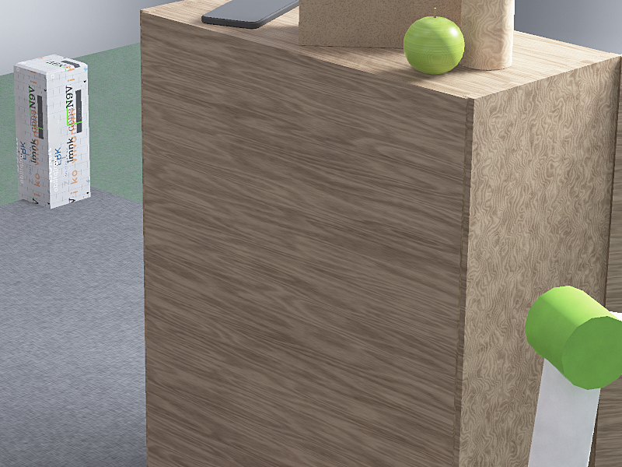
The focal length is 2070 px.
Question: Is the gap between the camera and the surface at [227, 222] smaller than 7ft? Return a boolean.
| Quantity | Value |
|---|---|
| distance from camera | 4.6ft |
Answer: True.

